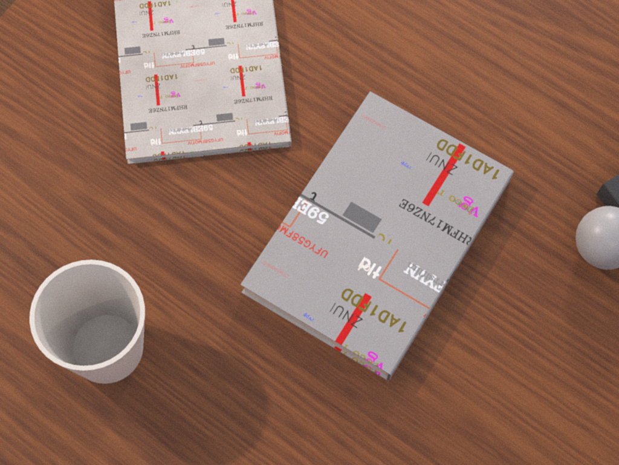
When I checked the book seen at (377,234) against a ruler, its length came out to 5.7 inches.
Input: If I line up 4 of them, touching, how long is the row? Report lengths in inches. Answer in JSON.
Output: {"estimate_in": 22.8}
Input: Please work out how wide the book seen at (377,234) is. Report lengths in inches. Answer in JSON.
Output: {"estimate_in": 3.9}
